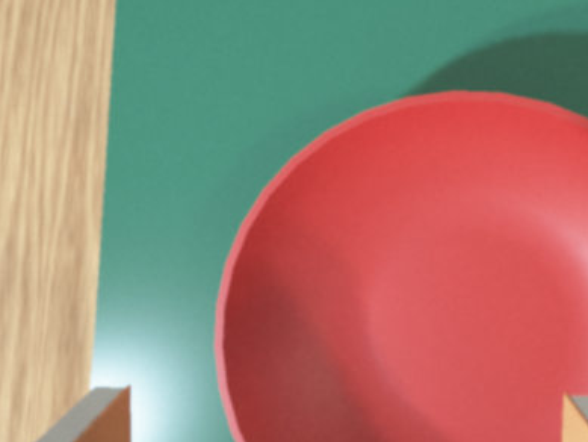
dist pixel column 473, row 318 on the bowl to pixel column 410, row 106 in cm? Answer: Around 9 cm.
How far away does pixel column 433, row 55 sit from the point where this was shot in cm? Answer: Around 23.3 cm.
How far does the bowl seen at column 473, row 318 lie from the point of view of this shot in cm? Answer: Around 23.5 cm.
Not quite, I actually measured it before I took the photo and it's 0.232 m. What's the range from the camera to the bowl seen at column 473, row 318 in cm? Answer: 23.2 cm.
